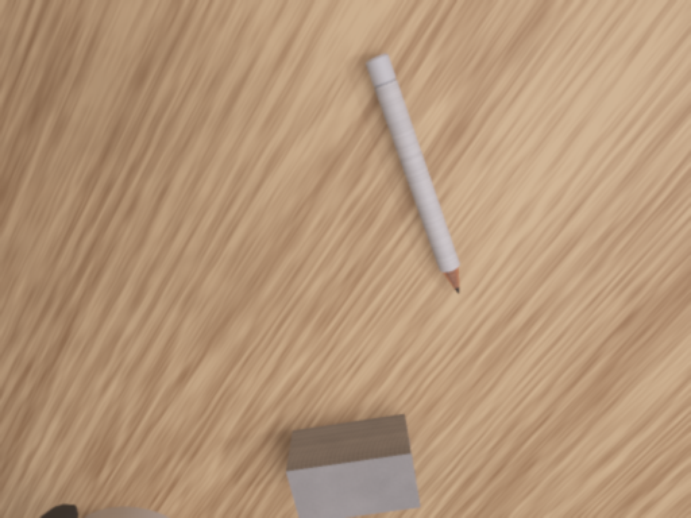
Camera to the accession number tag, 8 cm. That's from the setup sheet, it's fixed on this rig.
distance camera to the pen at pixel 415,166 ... 24 cm.
